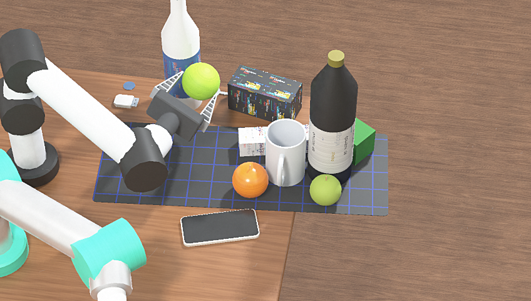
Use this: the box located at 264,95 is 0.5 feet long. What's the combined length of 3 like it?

1.5 feet

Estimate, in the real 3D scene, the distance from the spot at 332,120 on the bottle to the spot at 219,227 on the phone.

0.9 feet

